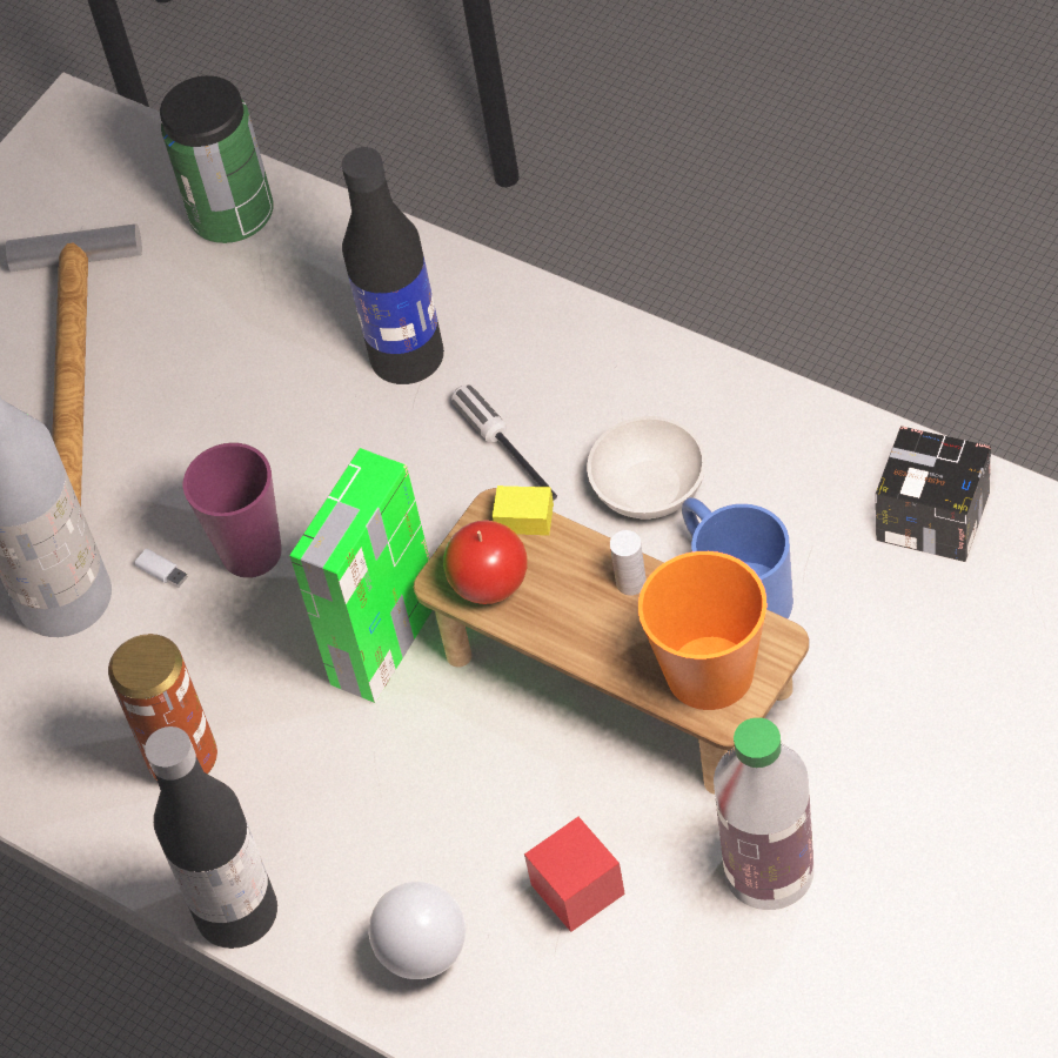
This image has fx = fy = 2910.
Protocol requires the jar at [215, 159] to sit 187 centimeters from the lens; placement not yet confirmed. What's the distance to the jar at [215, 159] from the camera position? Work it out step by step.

Actual size ~ 7.0 cm
Edge pixels: (174, 171), (257, 146)
Apparent size = sqrt((257 - 174)**2 + (171 - 146)**2) = 87 px
Distance = focal length * actual size / apparent size = 2910 * 7.0 / 87 = 234.1 cm
